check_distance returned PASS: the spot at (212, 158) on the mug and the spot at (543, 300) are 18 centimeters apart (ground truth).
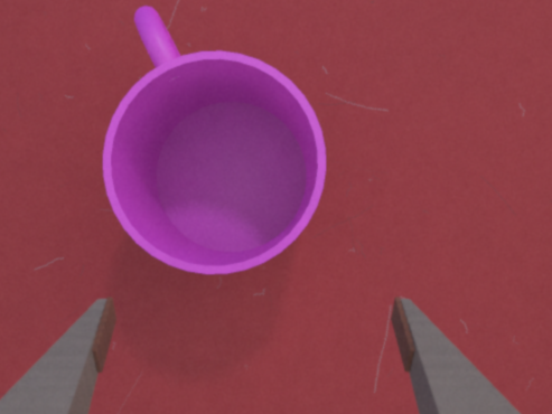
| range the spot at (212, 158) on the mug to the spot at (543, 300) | 18 centimeters |
